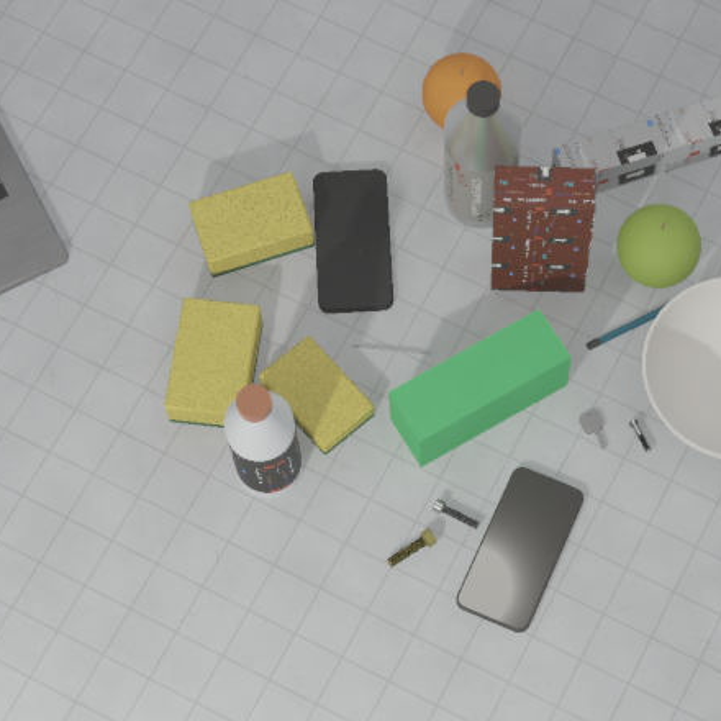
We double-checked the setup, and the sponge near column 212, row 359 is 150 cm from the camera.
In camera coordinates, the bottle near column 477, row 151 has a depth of 147 cm.
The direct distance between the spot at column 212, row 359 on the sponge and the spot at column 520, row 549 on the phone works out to 26 cm.
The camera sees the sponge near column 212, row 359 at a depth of 150 cm.
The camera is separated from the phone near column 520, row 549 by 147 cm.
